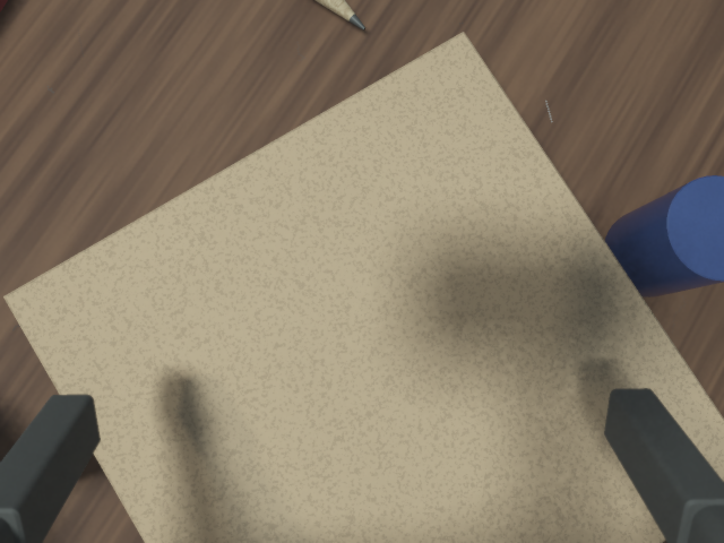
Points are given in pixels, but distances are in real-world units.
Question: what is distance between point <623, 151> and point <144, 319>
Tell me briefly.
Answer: Looks like 169 mm.

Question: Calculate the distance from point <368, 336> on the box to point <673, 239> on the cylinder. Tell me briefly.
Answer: Estimated: 89 mm.

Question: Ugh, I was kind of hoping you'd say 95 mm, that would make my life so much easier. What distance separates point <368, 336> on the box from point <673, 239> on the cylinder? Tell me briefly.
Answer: Around 89 mm.

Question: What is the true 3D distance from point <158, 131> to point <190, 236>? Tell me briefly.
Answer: 55 mm

